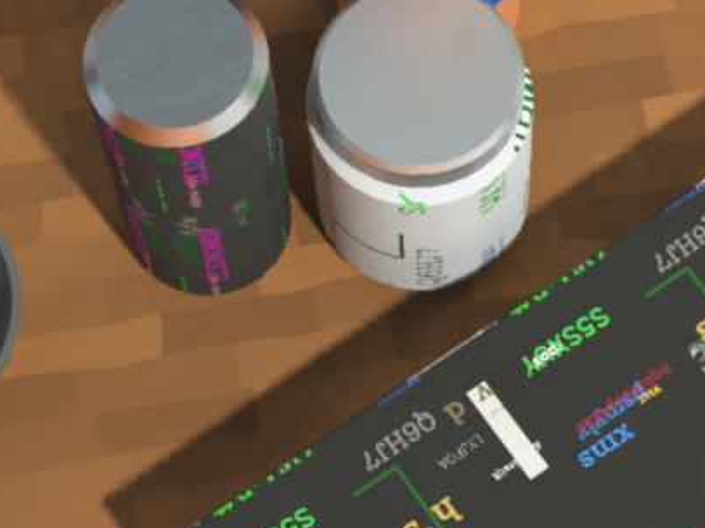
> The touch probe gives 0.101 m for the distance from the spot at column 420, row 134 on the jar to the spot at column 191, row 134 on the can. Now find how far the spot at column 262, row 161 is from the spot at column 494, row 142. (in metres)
0.097 m
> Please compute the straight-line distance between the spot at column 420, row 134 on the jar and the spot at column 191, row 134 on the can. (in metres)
0.101 m
